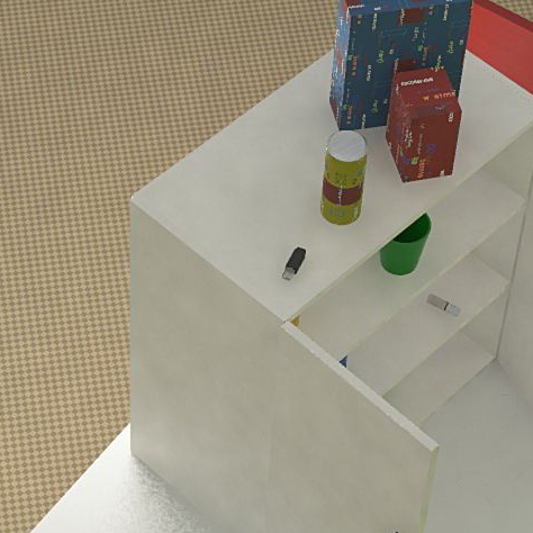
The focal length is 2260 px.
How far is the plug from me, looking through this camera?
288 centimeters.
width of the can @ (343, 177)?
5 centimeters.
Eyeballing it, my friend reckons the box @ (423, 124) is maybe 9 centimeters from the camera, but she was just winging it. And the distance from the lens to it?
292 centimeters.
